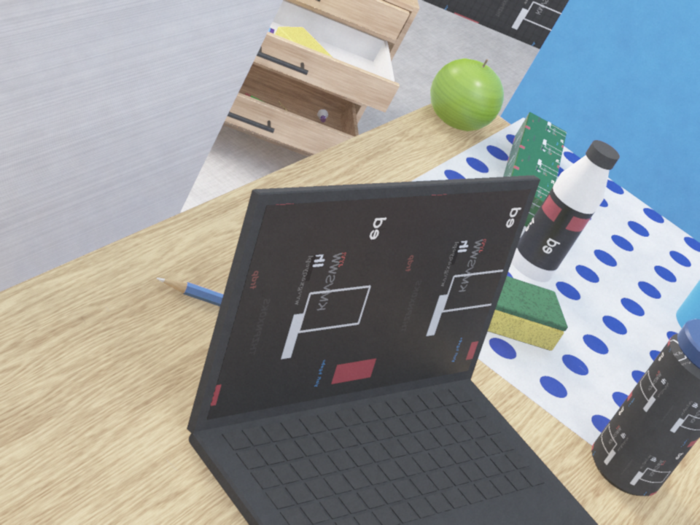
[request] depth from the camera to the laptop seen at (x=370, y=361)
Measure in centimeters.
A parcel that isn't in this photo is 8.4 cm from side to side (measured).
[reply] 118.4 cm
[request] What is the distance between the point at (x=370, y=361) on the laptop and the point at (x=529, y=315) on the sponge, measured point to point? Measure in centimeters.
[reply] 25 cm
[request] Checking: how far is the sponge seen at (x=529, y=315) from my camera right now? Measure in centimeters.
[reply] 138.4 cm
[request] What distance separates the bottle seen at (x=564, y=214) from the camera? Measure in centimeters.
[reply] 146.8 cm
